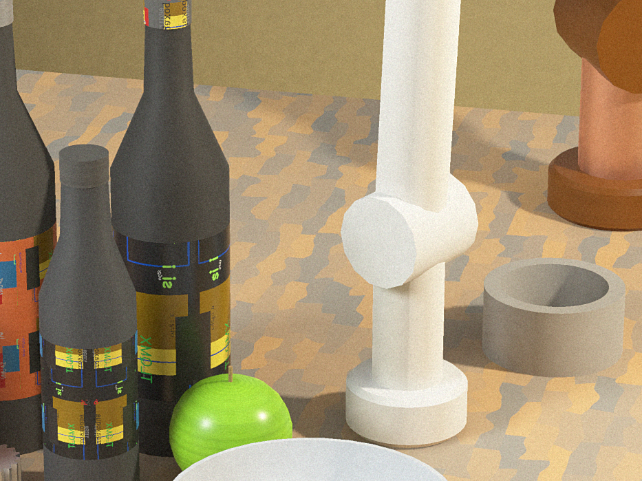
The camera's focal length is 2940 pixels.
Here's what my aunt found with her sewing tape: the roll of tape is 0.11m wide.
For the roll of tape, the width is 0.11m.
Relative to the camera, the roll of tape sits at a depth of 2.28m.
